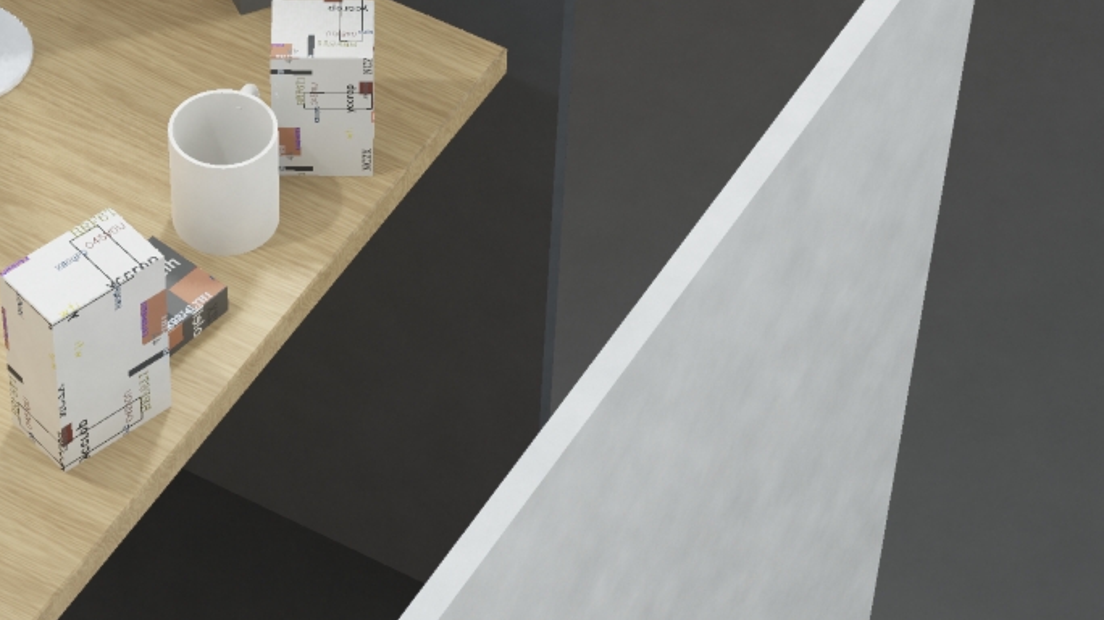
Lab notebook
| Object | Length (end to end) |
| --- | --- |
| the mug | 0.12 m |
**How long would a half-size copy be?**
0.06 m

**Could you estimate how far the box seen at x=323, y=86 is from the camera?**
approx. 2.94 m

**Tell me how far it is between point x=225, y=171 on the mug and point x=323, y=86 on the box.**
approx. 0.11 m

